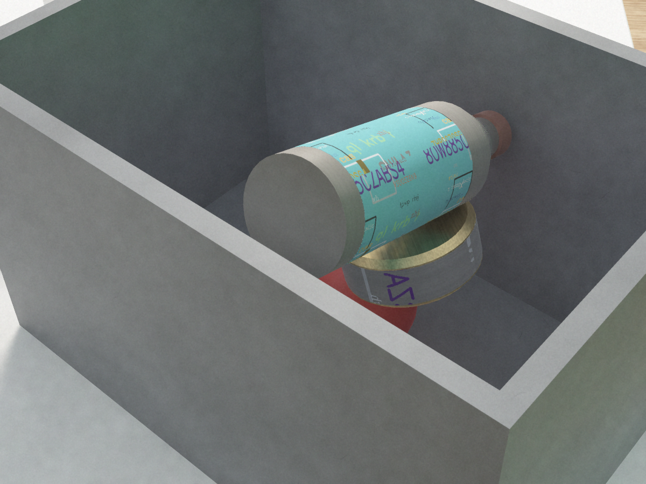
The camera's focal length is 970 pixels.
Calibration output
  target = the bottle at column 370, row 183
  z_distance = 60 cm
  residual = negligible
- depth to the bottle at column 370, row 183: 60 cm
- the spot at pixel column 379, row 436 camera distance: 55 cm
